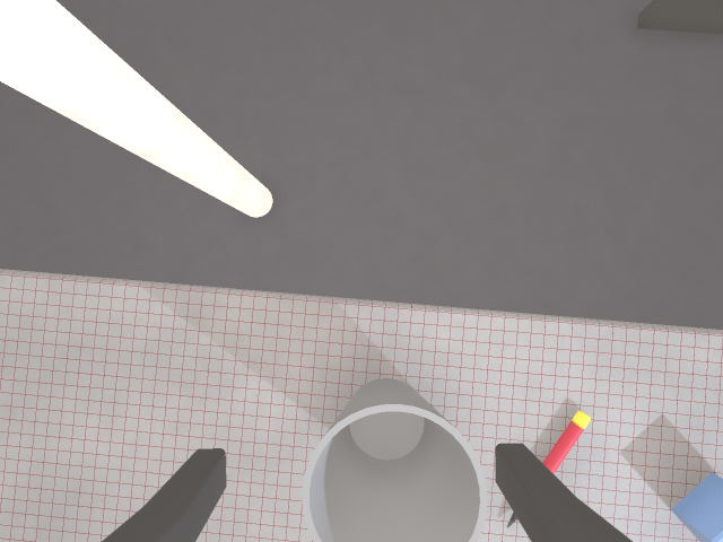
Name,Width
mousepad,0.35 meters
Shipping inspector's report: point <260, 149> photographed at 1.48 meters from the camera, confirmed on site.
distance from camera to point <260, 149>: 1.48 meters
